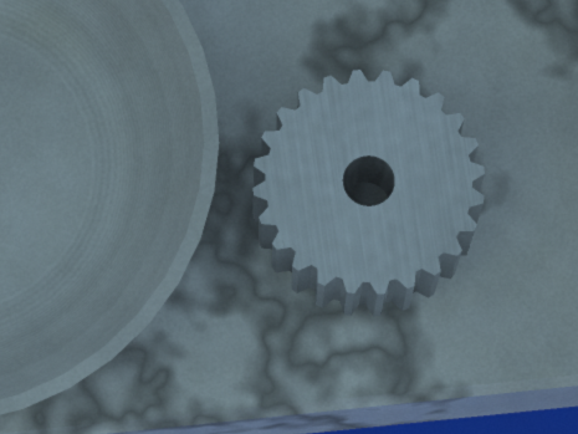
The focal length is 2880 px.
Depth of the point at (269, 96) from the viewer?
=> 60.7cm
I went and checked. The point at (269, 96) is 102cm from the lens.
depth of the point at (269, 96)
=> 102cm
